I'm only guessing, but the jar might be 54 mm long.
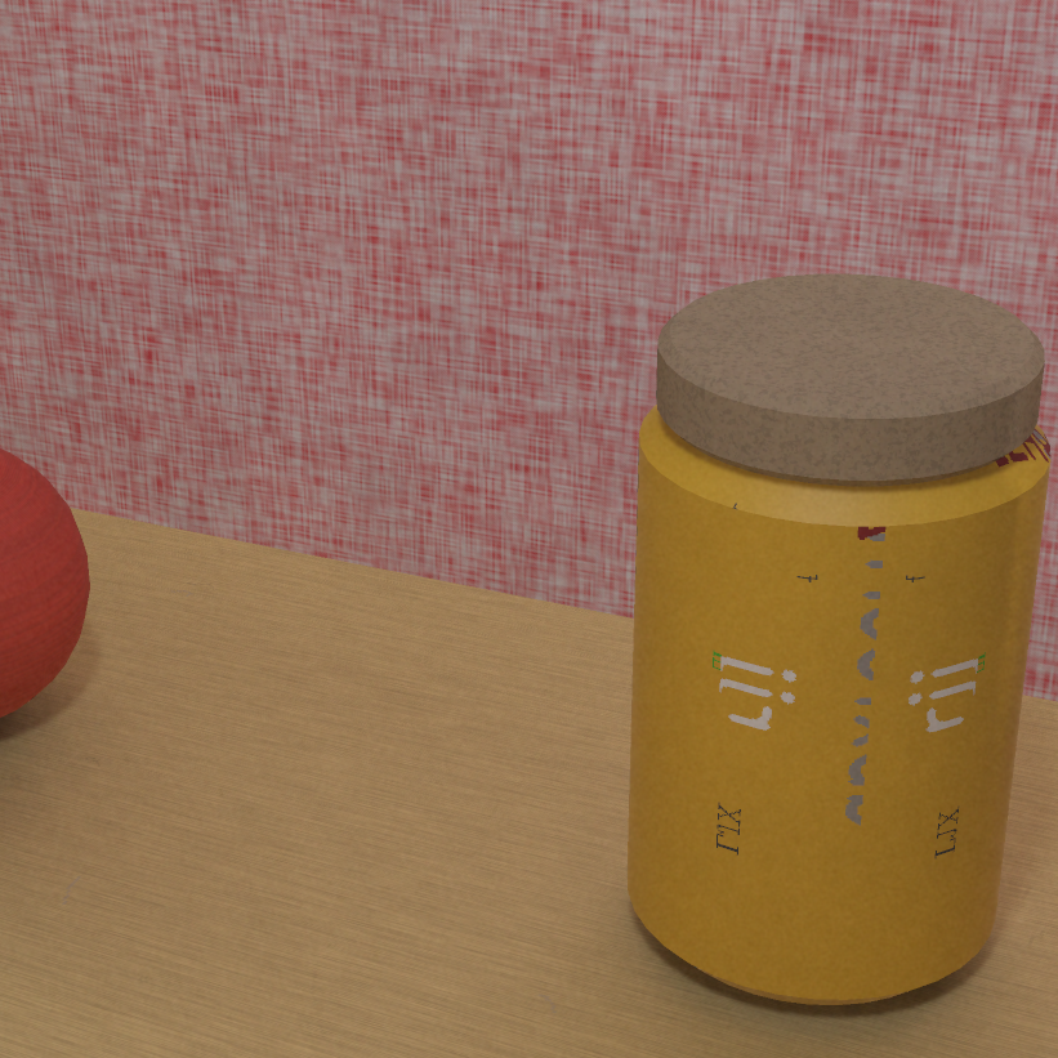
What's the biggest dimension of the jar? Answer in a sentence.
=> The overall length of the jar works out to 135 mm.
